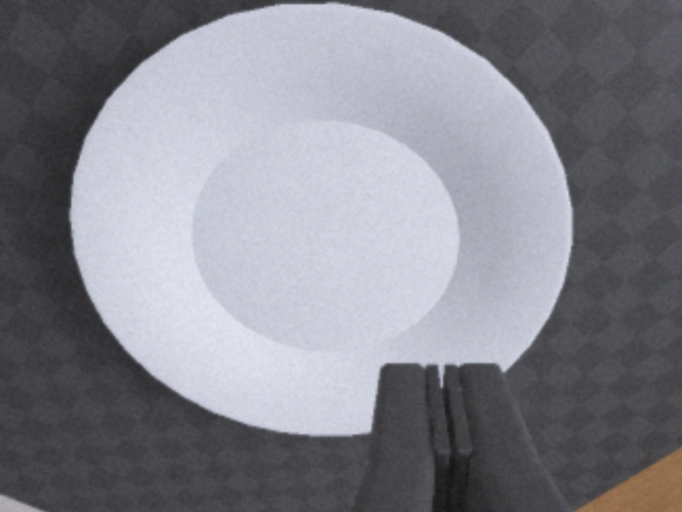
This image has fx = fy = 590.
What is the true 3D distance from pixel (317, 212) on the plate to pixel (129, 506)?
Roughly 25.1 centimeters in a straight line.
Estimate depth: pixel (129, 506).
About 38.2 centimeters from the camera.
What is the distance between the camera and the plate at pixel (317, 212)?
Roughly 26.4 centimeters.
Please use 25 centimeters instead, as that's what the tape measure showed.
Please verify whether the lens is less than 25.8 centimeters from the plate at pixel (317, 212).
yes
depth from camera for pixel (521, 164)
The camera is 22.5 centimeters from pixel (521, 164).
